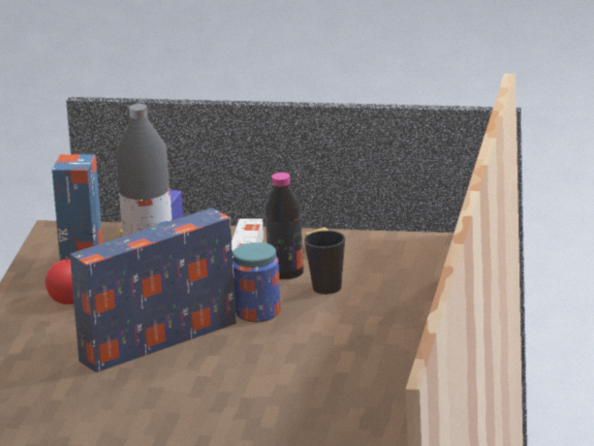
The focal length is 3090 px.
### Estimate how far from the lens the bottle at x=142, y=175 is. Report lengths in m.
About 5.33 m.

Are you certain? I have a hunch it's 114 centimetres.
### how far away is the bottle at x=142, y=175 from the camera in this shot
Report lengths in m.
About 5.33 m.

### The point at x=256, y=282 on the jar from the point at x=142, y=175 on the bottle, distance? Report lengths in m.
About 0.3 m.

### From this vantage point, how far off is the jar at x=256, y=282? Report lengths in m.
About 5.2 m.

